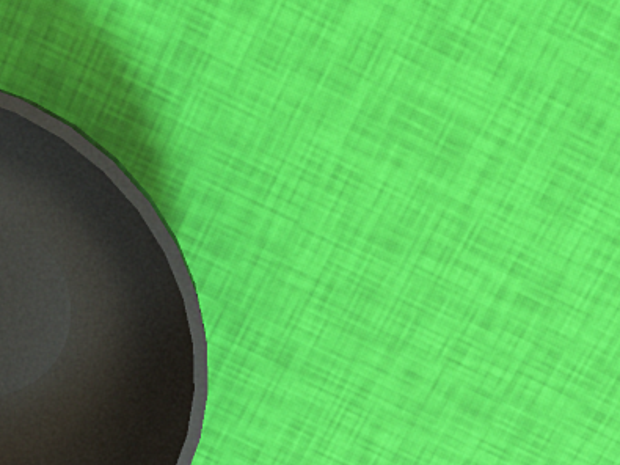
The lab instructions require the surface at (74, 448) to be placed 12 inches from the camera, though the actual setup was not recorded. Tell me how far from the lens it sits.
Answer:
approximately 10.6 inches
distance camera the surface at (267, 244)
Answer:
approximately 10.5 inches
